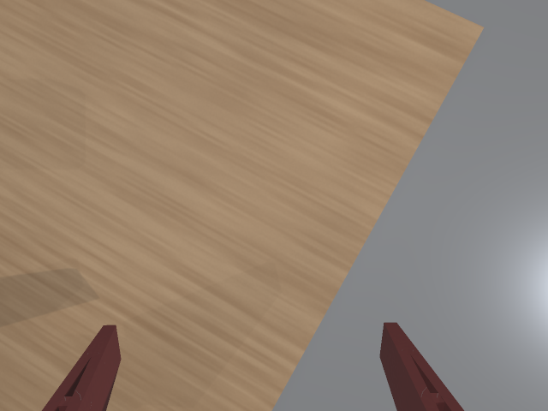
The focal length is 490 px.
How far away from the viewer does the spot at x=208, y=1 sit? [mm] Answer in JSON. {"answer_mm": 194}
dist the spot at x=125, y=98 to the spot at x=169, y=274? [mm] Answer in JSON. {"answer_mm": 74}
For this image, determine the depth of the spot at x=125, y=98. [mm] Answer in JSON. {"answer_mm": 196}
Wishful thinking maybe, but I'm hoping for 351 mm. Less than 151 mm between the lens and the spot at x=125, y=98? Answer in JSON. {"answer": false}
